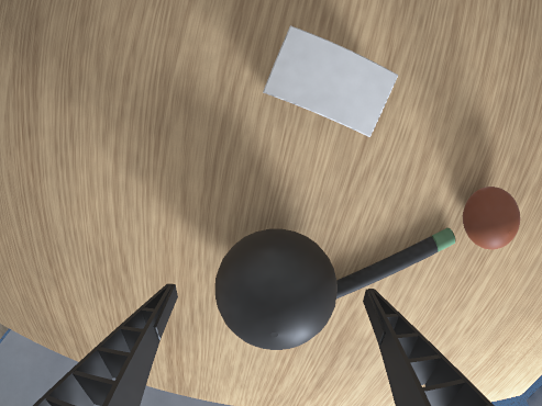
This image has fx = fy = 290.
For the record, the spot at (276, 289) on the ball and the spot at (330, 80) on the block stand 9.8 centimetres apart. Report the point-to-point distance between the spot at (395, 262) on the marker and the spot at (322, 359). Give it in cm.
12.7 centimetres
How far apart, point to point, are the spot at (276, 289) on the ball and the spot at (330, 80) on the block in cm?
9.8 centimetres
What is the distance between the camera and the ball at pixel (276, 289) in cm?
13.1 centimetres
